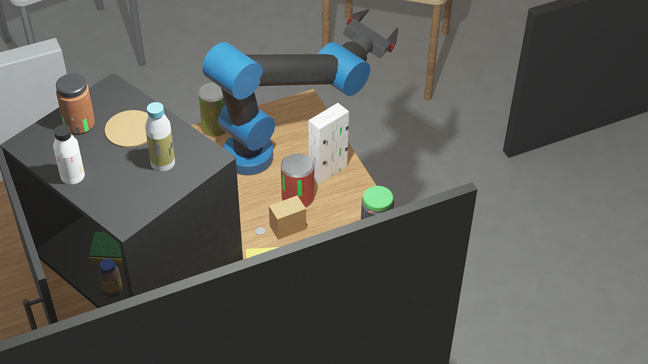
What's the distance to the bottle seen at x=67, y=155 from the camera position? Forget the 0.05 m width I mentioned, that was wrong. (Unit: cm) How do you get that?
Physical span ≈ 4.4 cm
Endpoints: (55, 157), (79, 151)
Apparent span = sqrt((79 - 55)^2 + (157 - 151)^2) = 25 px
Focal length ≈ 1120 px
Depth = focal length * physical span / apparent span = 1120 * 4.4 / 25 = 197.1 cm
